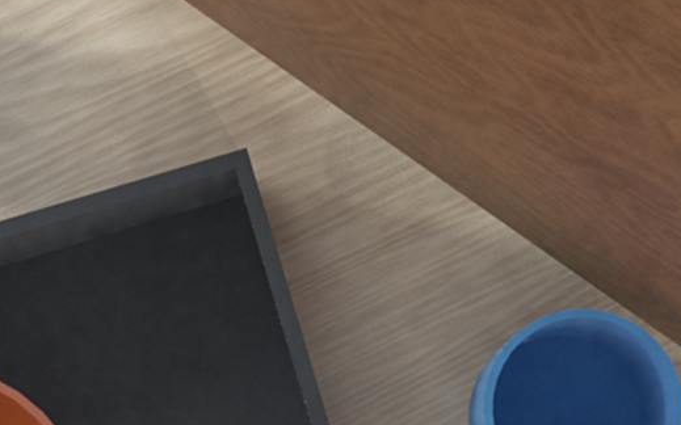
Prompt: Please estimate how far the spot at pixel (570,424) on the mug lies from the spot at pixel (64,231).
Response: about 205 mm

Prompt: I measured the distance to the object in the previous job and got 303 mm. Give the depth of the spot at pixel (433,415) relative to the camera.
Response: about 919 mm

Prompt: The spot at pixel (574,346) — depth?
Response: about 918 mm

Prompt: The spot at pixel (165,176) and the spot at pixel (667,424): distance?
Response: about 197 mm

